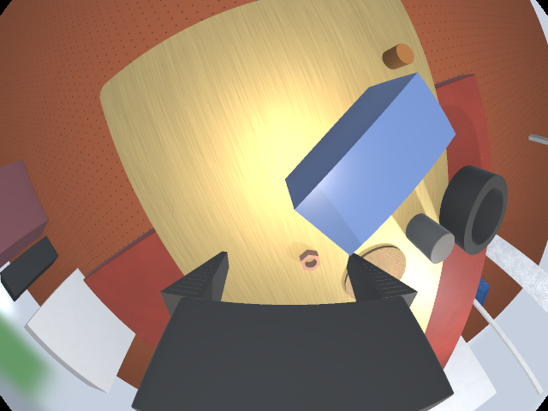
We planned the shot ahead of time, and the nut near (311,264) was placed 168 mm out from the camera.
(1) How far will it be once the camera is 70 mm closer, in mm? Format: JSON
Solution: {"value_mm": 98}
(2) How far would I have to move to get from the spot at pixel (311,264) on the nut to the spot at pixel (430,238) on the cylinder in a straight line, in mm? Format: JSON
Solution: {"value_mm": 102}
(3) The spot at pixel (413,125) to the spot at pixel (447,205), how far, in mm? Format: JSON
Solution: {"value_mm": 124}
